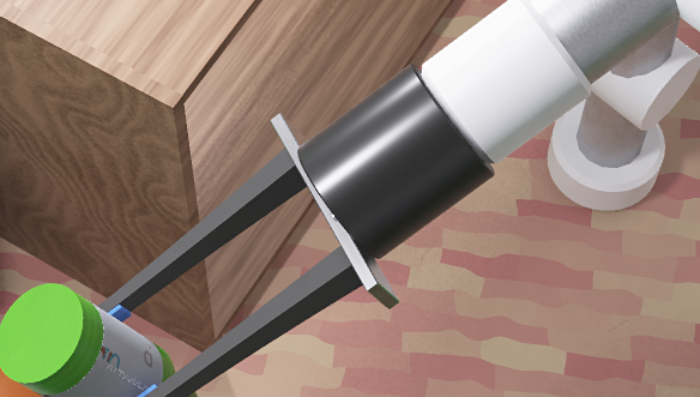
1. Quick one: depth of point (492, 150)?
approximately 69.8 centimeters
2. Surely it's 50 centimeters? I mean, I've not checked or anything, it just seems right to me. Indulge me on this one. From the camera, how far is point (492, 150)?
approximately 69.8 centimeters
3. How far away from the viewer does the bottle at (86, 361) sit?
approximately 69.6 centimeters
